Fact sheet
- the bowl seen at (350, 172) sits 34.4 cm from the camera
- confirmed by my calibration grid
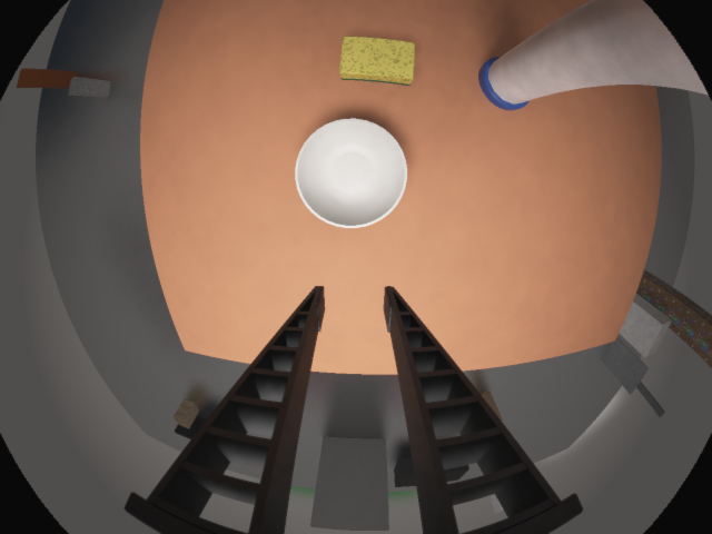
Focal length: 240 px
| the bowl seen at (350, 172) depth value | 34.4 cm |
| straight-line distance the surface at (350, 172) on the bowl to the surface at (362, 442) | 261.2 cm |
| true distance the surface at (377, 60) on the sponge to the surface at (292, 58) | 13.9 cm |
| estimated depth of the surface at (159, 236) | 39.5 cm |
